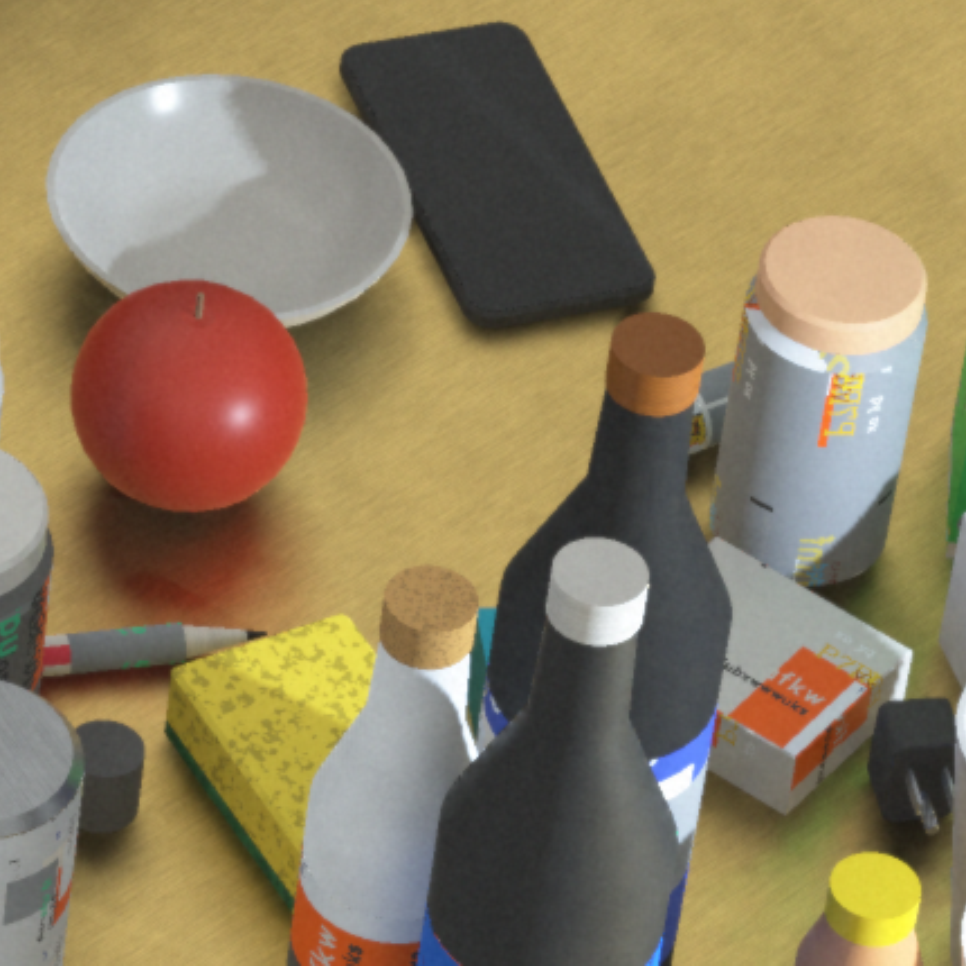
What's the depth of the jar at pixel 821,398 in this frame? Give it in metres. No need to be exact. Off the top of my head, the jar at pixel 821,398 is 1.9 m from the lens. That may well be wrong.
3.2 m.
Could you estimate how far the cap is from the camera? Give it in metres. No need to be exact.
3.1 m.
